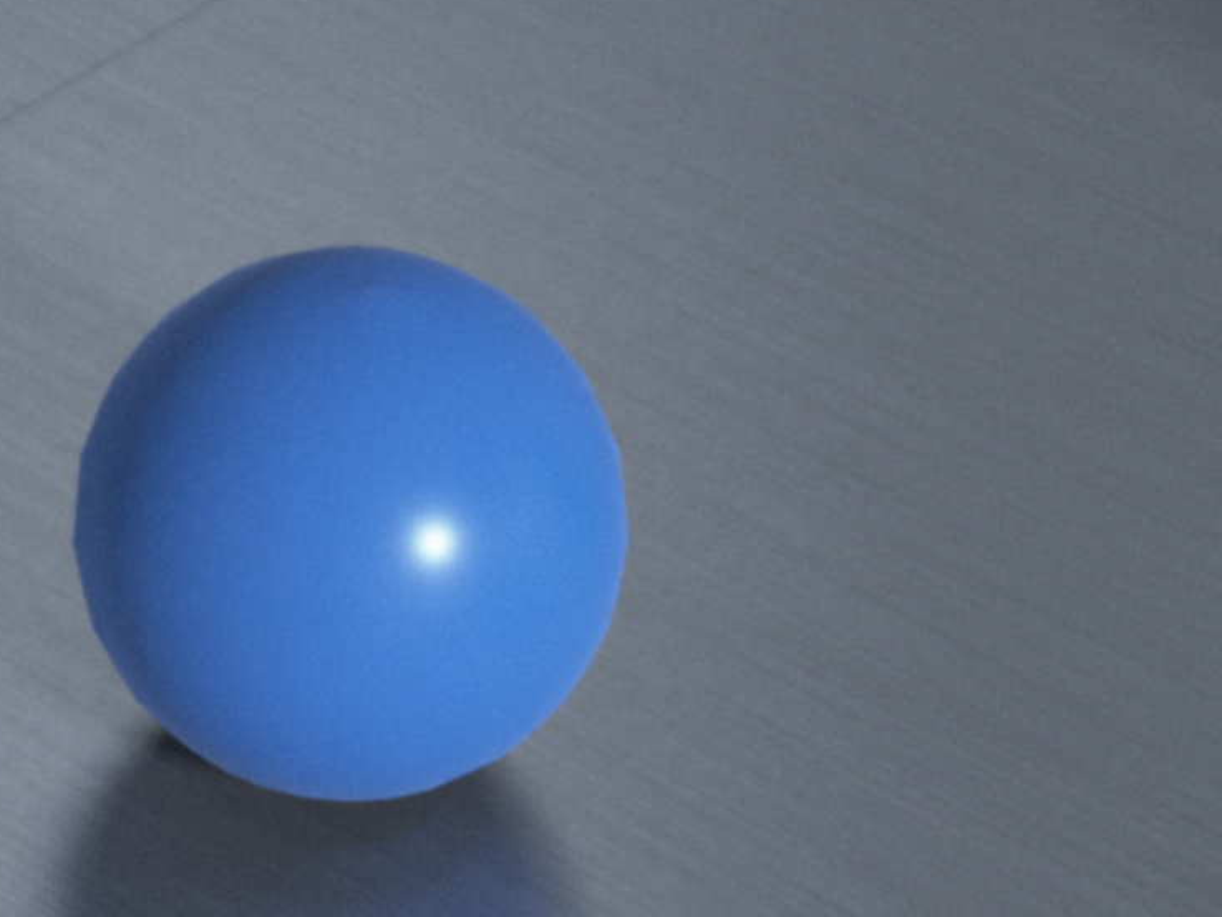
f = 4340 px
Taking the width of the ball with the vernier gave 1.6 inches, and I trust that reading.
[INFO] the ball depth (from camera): 12.1 inches.
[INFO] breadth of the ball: 1.6 inches.
